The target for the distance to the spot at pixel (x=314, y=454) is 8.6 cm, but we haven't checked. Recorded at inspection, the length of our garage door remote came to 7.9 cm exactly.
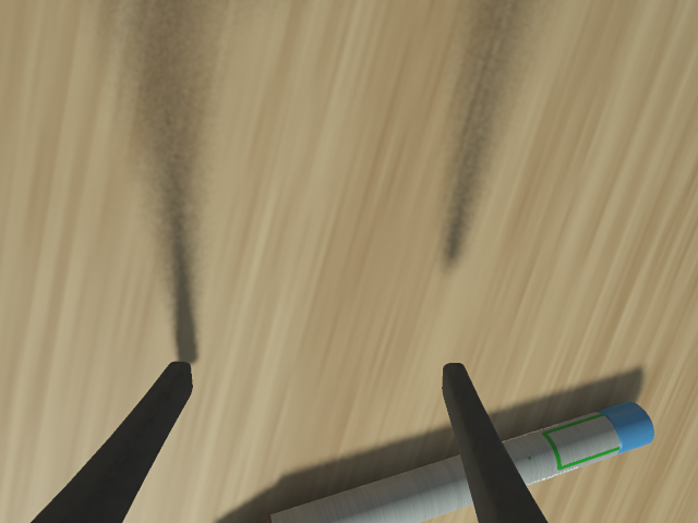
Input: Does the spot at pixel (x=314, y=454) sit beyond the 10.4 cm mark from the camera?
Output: yes
